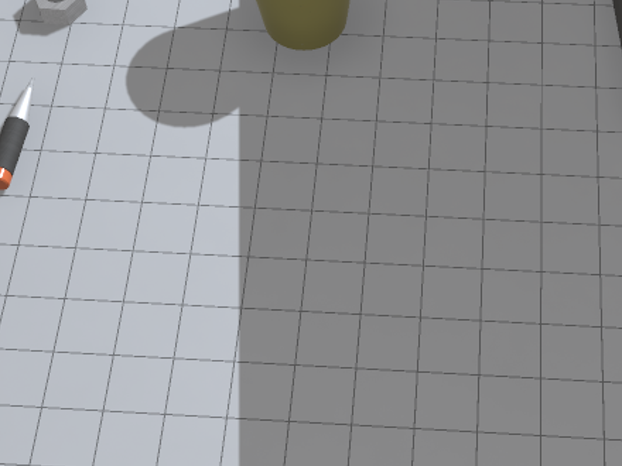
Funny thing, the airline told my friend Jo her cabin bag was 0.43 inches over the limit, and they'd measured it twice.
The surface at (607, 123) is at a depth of 37 inches.
